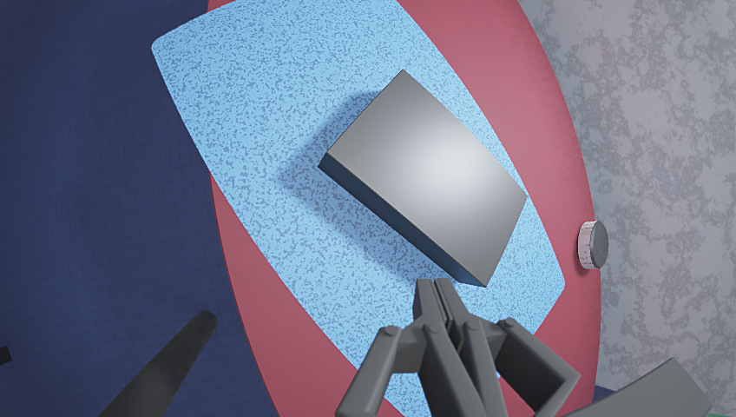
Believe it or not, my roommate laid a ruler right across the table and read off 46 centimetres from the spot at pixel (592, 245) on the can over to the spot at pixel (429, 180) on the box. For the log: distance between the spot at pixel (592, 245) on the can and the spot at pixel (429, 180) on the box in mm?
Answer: 460 mm
